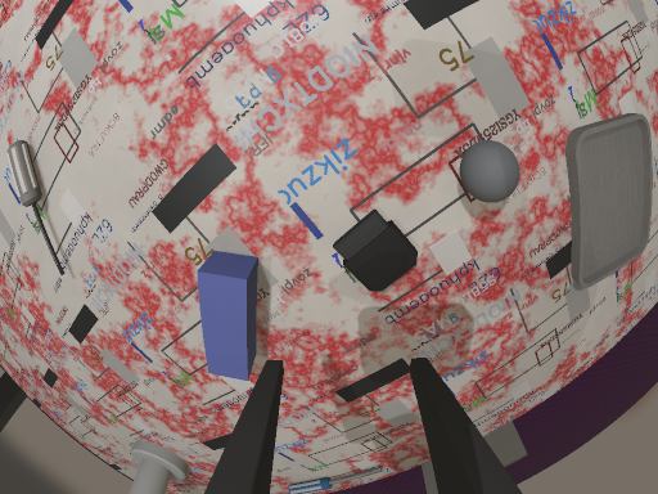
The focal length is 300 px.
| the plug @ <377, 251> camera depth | 0.173 metres |
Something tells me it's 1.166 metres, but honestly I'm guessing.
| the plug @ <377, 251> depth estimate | 0.173 metres |
